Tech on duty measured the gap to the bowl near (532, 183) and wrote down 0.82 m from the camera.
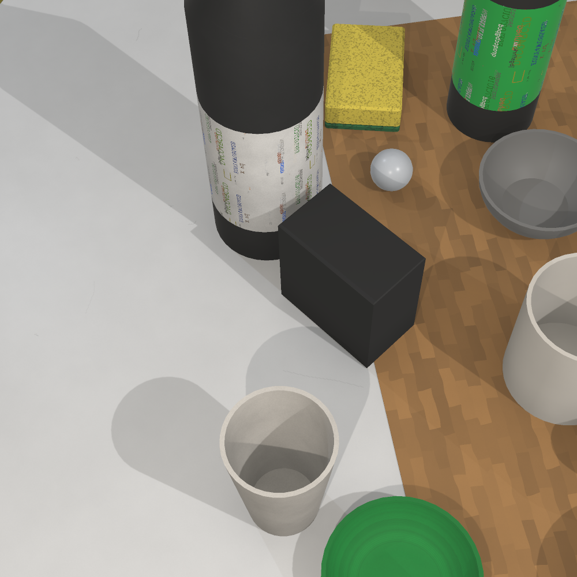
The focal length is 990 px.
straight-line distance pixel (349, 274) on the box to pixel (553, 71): 0.349 m.
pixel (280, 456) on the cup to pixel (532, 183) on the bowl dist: 0.323 m.
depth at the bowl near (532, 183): 0.82 m.
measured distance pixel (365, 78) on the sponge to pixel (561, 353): 0.33 m.
